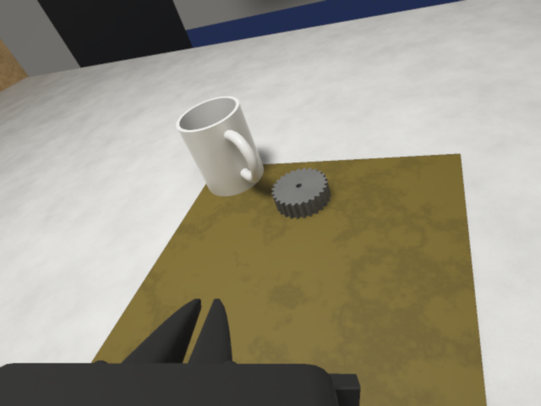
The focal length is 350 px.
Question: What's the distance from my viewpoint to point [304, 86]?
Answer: roughly 20.5 in

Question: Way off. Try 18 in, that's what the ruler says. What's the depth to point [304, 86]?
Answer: 18 in

